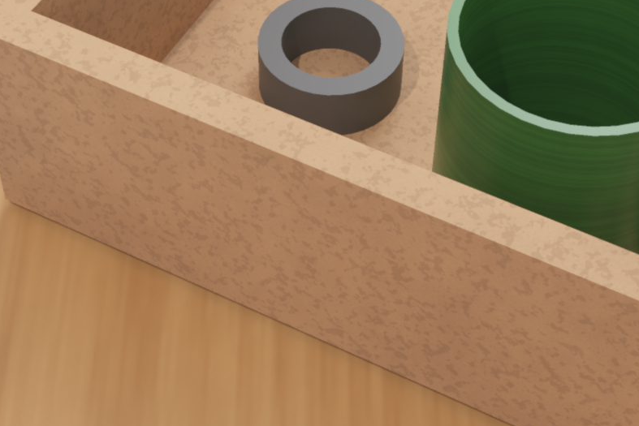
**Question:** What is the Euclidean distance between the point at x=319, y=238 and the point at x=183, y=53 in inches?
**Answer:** About 5.1 inches

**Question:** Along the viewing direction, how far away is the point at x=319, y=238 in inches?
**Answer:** About 15.9 inches

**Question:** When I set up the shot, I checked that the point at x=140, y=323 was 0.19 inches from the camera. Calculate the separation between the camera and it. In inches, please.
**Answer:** About 17.5 inches, going by the photo. Is 0.19 inches a typo?

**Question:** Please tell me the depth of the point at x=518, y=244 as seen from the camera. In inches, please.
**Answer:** About 14.5 inches

